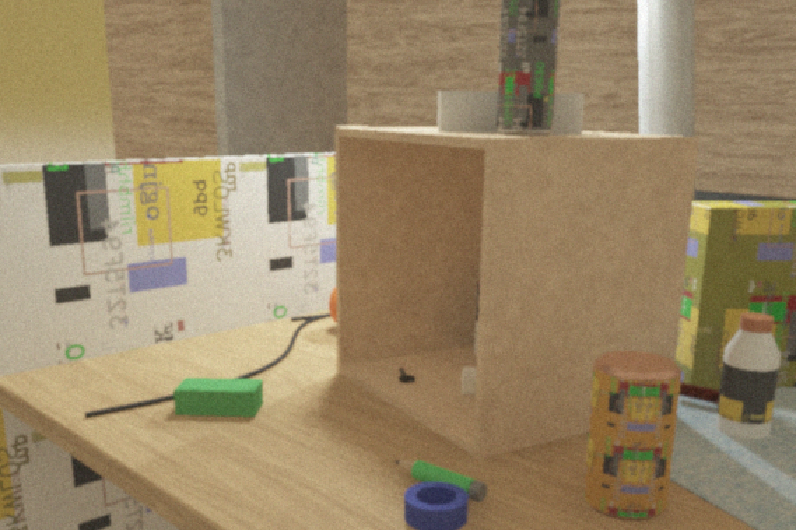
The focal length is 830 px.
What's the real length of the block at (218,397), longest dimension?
Roughly 8.9 centimetres at its longest.
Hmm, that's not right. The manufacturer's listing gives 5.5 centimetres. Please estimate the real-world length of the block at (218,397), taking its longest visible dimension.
The stated value is 5.5 centimetres.
